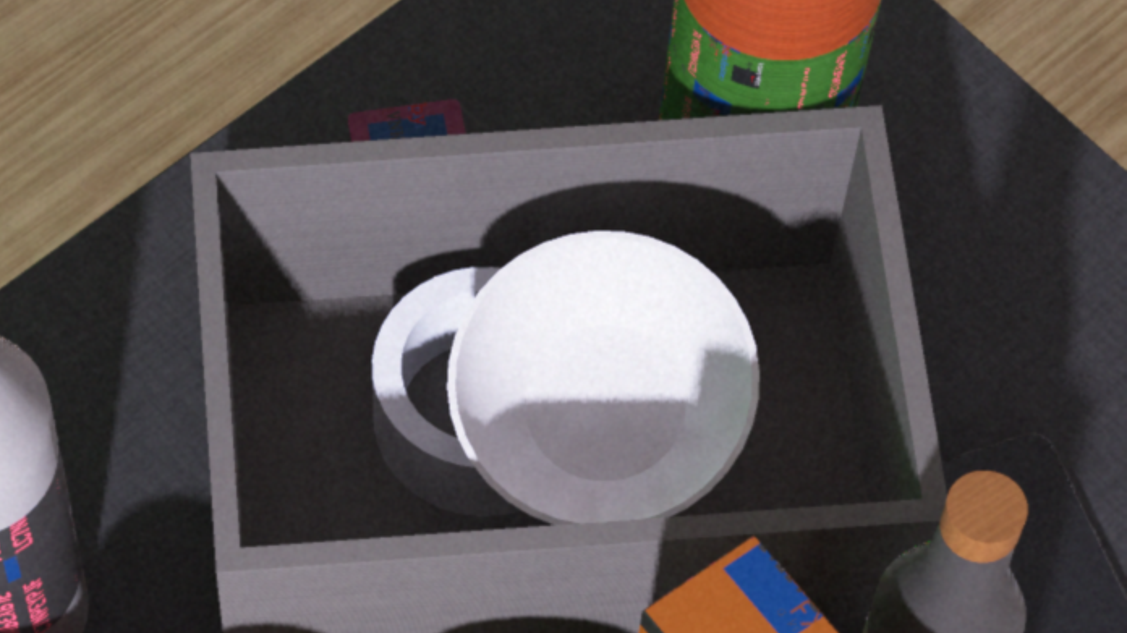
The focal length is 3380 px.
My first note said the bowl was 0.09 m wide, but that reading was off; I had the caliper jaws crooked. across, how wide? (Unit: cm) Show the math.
Distance from the camera: about 143.6 cm
Edge pixels: (448, 387), (757, 365)
Size in pixels = sqrt((757 - 448)^2 + (387 - 365)^2) = 310 px
Actual size = distance from the camera * size in pixels / focal length = 143.6 * 310 / 3380 = 13.2 cm
